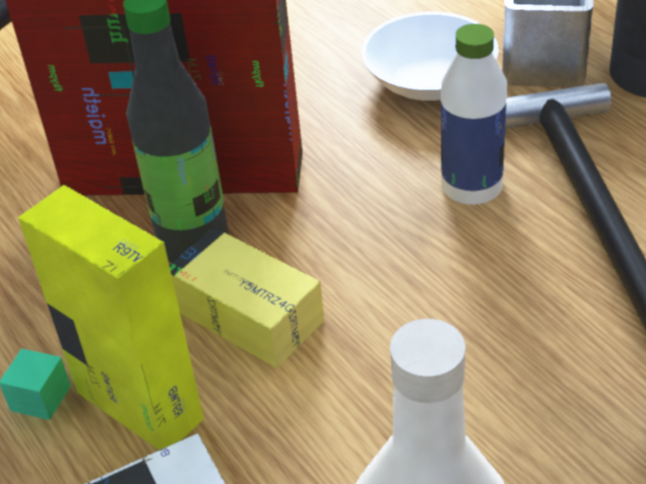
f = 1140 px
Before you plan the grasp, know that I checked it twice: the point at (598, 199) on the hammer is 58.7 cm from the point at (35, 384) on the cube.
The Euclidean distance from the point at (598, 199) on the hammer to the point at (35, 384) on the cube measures 58.7 cm.
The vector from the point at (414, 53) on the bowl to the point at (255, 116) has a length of 31.8 cm.
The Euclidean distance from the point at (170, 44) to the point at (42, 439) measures 37.7 cm.
